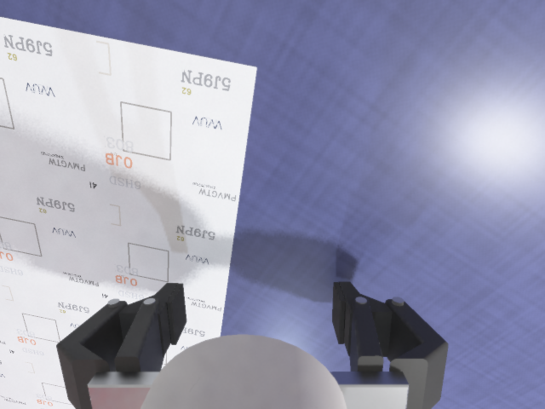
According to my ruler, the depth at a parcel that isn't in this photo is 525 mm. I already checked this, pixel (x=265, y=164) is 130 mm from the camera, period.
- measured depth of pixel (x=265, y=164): 130 mm
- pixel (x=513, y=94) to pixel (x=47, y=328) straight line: 267 mm
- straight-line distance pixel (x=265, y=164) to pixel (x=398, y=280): 86 mm
